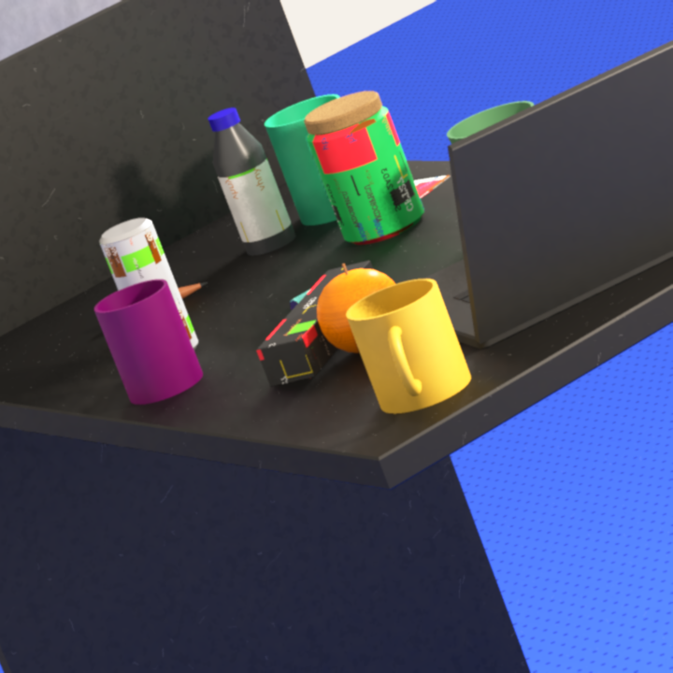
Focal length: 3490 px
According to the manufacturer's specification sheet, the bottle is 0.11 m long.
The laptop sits 2.14 m from the camera.
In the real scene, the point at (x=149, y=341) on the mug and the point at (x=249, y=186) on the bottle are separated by 0.29 m, point to point.
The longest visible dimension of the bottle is 0.11 m.
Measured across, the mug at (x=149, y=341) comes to 0.05 m.
